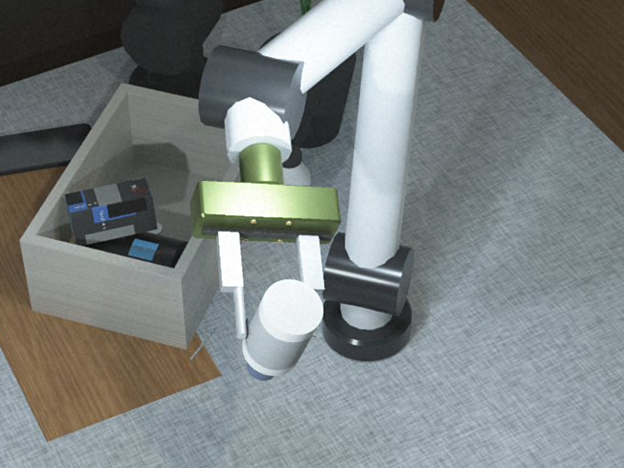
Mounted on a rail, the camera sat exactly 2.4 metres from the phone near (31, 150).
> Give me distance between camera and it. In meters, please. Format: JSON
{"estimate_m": 2.4}
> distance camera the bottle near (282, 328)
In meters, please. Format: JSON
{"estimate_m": 1.58}
